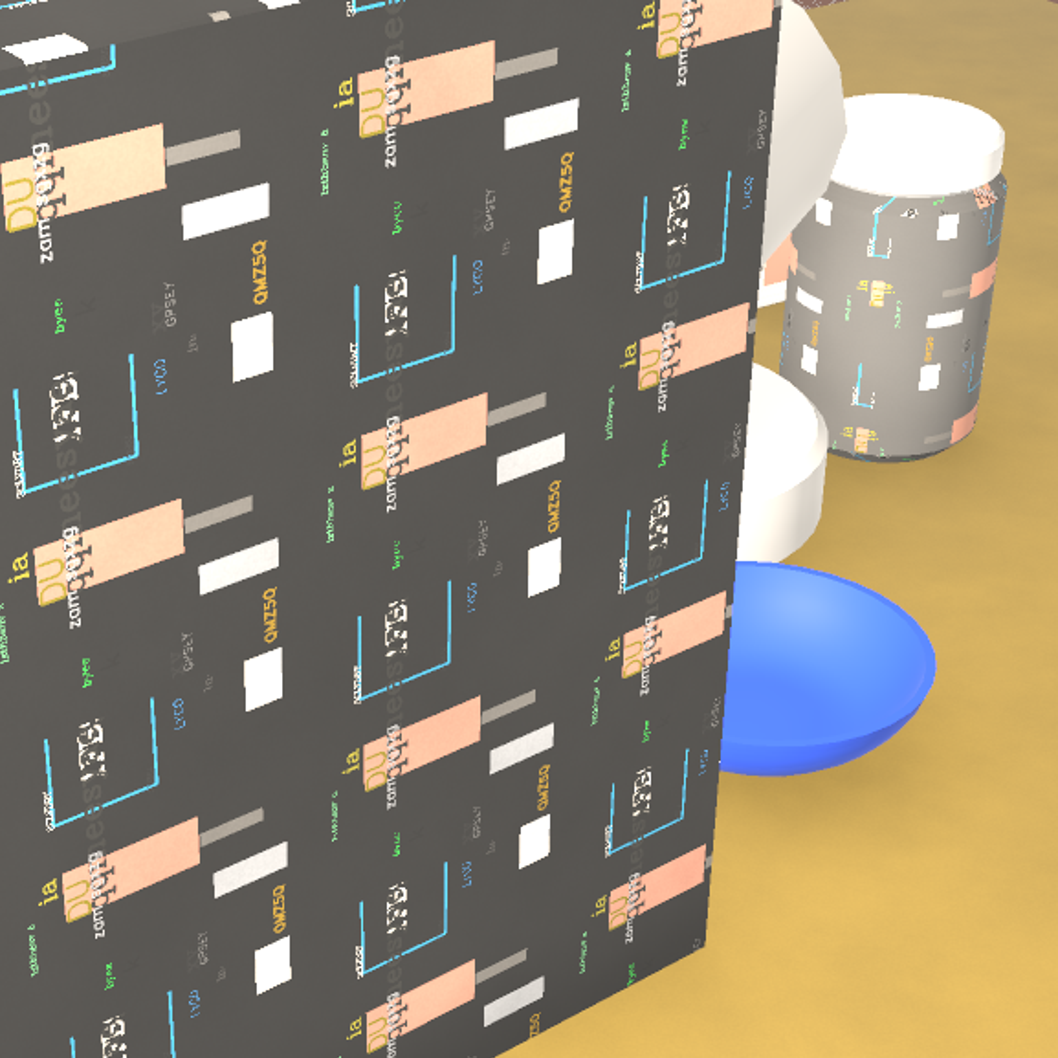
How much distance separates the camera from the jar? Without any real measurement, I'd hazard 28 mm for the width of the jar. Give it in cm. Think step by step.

Actual span ≈ 7.2 cm
Endpoints: (788, 264), (992, 291)
Apparent span = √((992 − 788)² + (291 − 264)²) = 206 px
Focal length ≈ 2420 px
Depth = focal length × actual span ÷ apparent span = 2420 × 7.2 ÷ 206 = 84.6 cm
